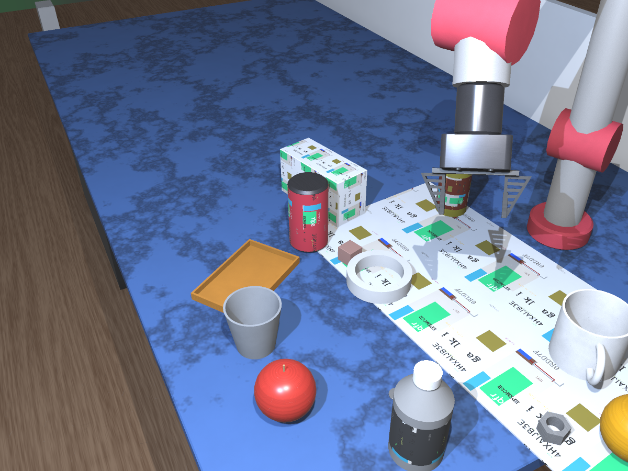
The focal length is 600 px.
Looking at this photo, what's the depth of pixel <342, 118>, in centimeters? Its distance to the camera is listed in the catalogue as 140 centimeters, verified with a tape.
140 centimeters from the camera.
